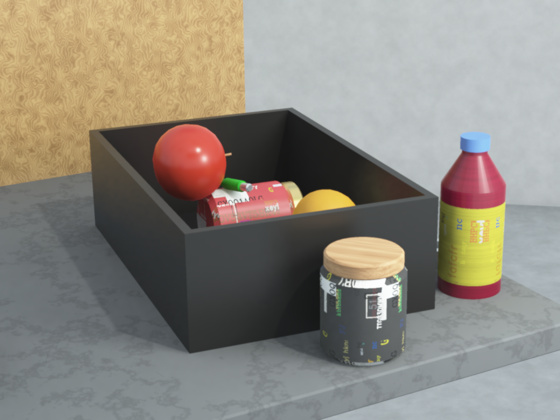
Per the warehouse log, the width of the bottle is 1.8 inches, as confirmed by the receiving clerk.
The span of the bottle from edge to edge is 1.8 inches.
